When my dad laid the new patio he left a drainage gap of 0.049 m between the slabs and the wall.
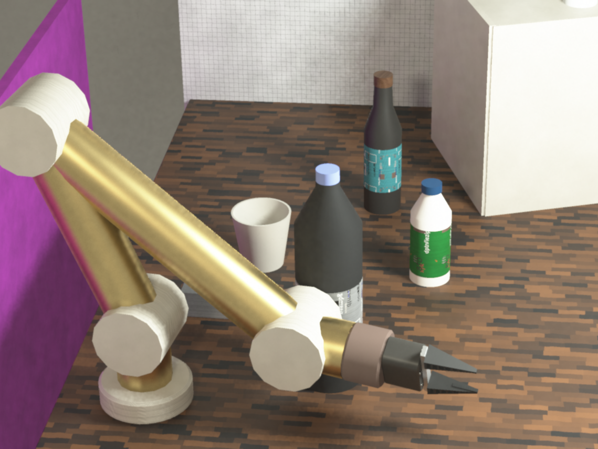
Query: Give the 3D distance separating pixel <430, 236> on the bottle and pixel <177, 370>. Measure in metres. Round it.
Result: 0.4
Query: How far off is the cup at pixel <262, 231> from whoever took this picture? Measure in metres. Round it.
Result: 2.3
